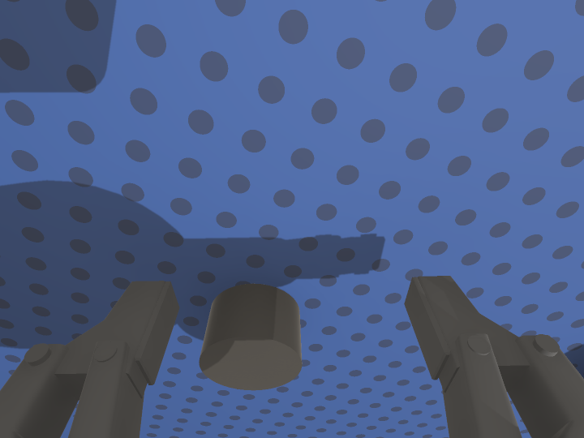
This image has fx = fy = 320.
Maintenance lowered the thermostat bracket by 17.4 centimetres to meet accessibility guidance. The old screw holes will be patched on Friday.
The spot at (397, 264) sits 11.8 centimetres from the camera.
